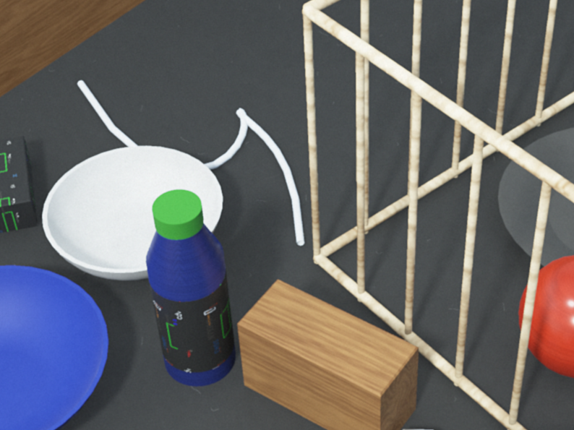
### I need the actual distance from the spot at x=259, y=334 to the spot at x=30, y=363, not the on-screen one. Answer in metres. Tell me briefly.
Estimated: 0.173 m.

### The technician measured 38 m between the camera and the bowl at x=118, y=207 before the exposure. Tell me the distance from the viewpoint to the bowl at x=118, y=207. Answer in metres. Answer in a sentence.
About 0.925 m, going by the photo. Is 38 m a typo?

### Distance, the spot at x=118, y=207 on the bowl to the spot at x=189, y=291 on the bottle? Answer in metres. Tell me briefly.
Around 0.203 m, point to point.

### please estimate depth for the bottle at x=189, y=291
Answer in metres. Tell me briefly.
Approximately 0.741 m.

